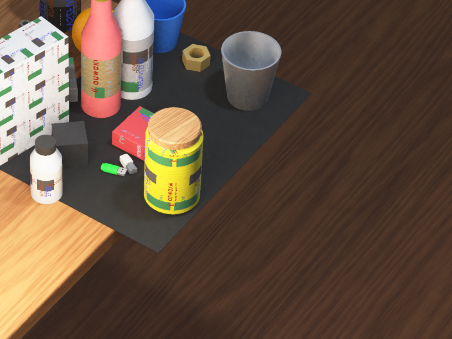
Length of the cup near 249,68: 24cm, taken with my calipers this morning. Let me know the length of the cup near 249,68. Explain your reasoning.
True span = 24.0 cm, as given
No estimate is needed, so the answer is 24.0 cm.
